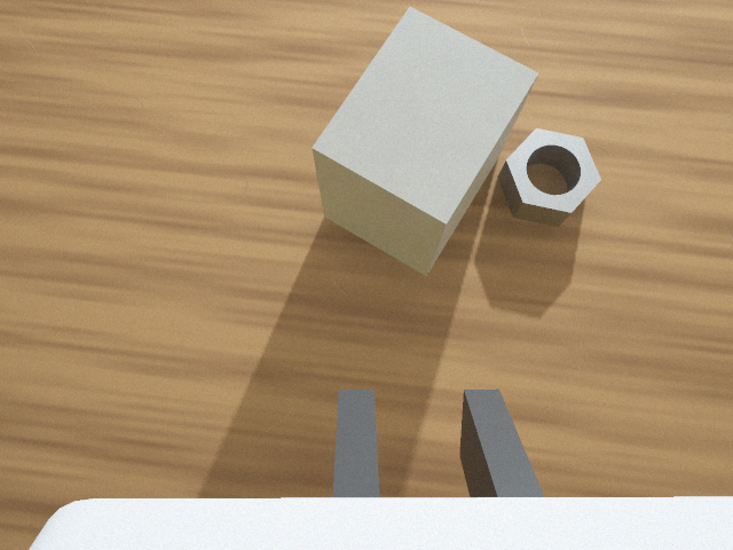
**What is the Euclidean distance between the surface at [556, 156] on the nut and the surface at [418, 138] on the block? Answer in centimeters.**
about 6.6 cm

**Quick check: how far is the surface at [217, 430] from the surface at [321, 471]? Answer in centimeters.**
about 3.3 cm

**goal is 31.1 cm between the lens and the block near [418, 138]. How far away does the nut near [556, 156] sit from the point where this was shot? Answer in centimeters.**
about 20.2 cm

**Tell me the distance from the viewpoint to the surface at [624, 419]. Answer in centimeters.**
about 18.8 cm

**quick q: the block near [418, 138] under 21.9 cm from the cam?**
yep

